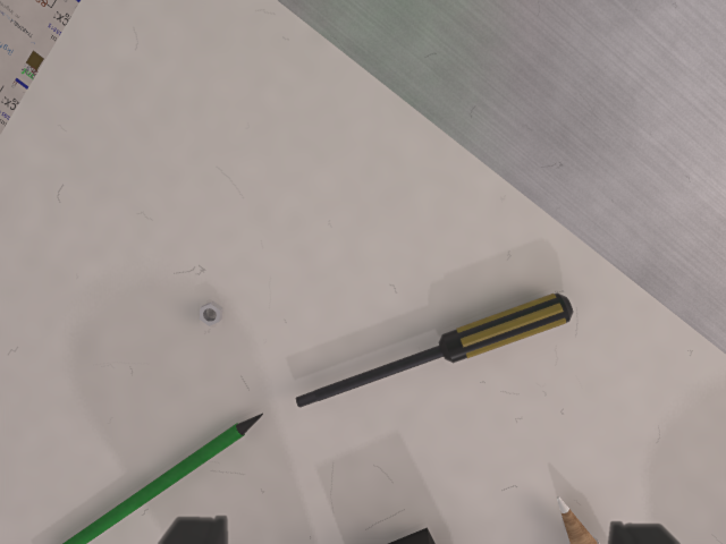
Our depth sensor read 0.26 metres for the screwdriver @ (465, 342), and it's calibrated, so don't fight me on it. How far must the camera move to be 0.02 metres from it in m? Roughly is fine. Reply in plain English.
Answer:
That comes to 0.24 metres.
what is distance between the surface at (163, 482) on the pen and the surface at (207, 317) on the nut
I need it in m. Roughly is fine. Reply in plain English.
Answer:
The straight-line distance between the surface at (163, 482) on the pen and the surface at (207, 317) on the nut is 0.09 metres.
